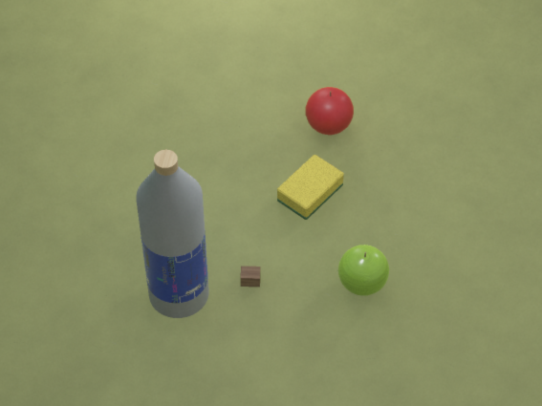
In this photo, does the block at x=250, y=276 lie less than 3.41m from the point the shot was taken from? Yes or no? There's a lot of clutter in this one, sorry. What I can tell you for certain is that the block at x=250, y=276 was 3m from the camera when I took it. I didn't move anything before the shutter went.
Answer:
Yes
